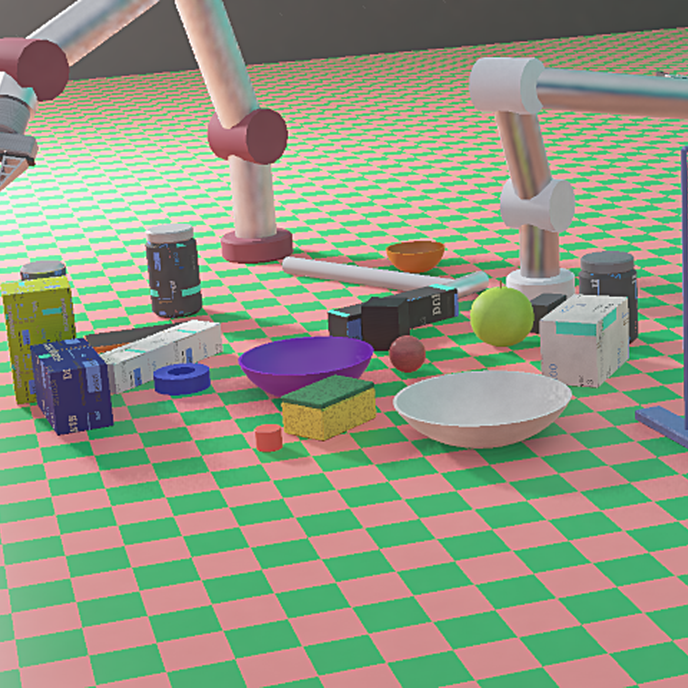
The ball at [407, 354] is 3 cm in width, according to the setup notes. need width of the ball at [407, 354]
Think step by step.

Real span = 3.0 cm (from the question)
There's nothing to calculate: the width is 3.0 cm.
